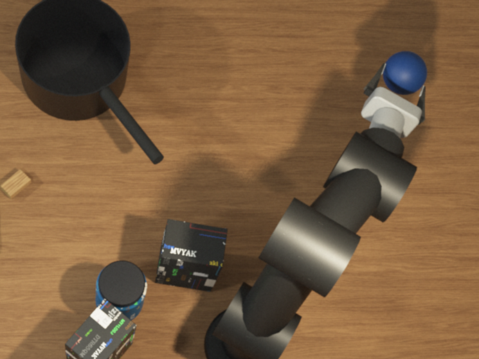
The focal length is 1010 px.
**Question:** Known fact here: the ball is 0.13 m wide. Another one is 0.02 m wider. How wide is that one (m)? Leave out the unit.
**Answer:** 0.15

